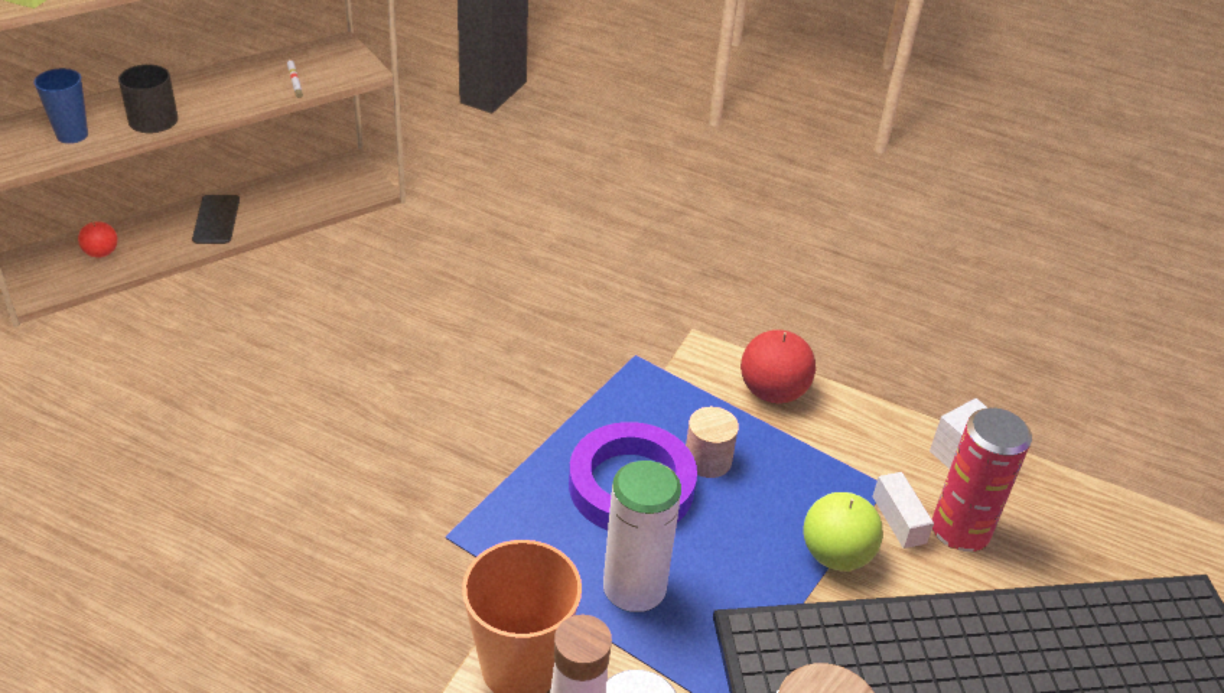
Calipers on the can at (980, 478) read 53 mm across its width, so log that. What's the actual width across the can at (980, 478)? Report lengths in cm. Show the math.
Actual size = 5.3 cm (given)
So the width is 5.3 cm.
